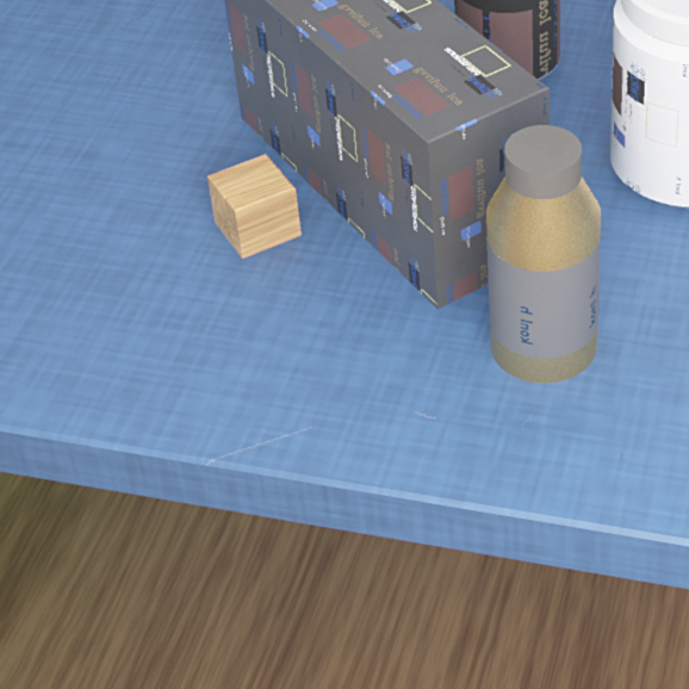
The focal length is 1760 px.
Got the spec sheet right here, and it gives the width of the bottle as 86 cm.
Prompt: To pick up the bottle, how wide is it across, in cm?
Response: About 4.4 cm, going by the photo. Is 86 cm a typo?

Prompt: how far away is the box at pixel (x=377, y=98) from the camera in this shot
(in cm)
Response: approx. 72.9 cm

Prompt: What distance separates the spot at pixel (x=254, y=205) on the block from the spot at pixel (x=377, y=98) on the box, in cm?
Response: approx. 8.8 cm

